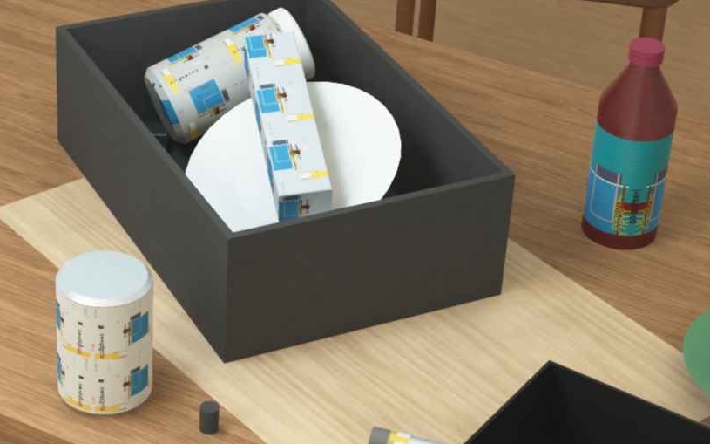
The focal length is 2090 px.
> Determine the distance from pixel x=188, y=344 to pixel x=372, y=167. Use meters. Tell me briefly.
roughly 0.22m
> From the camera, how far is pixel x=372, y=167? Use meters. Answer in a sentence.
Its depth is about 1.78m.
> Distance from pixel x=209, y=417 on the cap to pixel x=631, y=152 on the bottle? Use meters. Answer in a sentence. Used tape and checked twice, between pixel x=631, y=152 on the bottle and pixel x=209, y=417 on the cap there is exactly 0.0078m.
That 0.0078m doesn't fit this picture. I'd estimate 0.46m.
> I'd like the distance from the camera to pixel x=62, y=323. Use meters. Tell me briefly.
Looks like 1.59m.
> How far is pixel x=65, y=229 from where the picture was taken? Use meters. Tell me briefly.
Around 1.84m.
